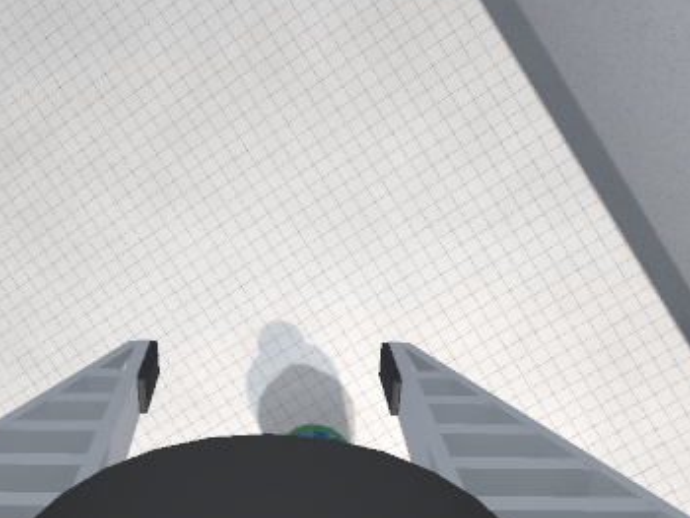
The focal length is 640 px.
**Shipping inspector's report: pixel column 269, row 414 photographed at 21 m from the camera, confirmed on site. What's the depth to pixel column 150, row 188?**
About 20 inches from the camera.

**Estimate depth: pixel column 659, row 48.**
18 inches, roughly.

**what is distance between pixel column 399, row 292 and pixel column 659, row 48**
About 9 inches.

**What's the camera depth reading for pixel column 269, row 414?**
21 m can't be right. It looks like about 21 inches.

